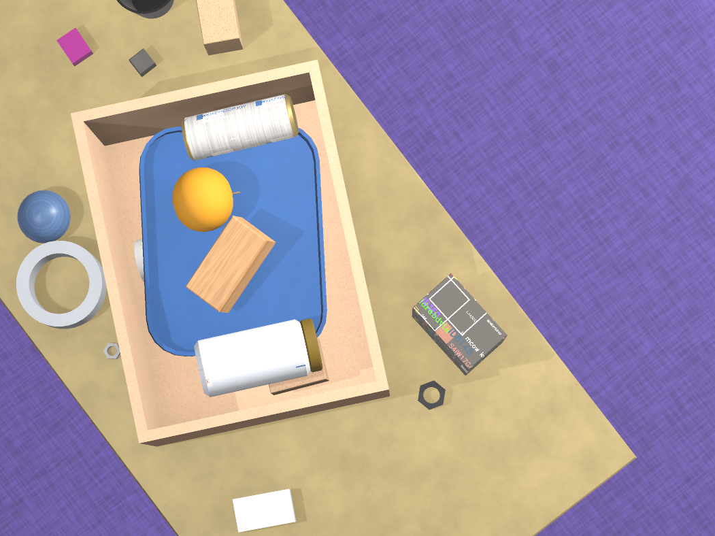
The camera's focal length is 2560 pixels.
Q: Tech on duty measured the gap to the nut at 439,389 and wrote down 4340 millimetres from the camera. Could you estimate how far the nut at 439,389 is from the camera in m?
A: The depth is 4.34 m.
